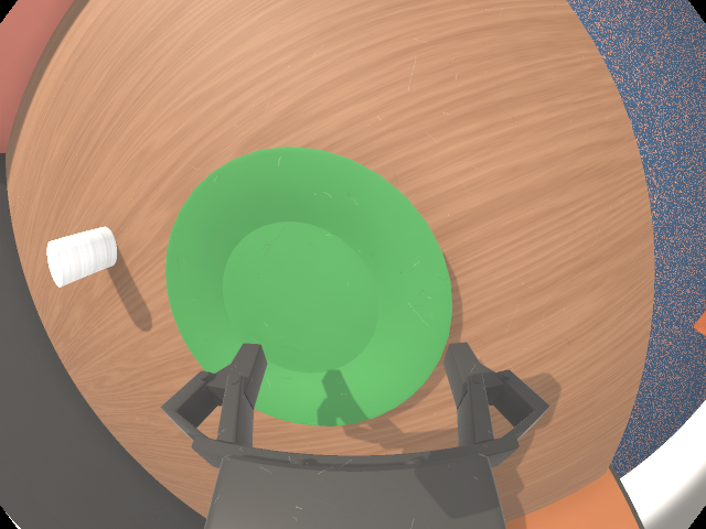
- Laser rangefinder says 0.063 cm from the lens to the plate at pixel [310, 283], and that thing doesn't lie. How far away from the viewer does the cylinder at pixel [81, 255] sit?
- 13.4 cm
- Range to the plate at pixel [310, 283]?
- It looks closer to 15.3 cm, so I'd double-check that 0.063 cm.
